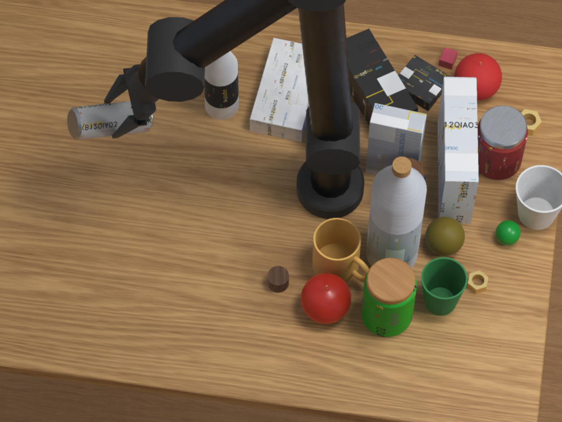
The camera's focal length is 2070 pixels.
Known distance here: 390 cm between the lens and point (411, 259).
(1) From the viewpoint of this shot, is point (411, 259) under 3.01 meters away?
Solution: No.
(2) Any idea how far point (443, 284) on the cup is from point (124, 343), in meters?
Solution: 0.61 meters.
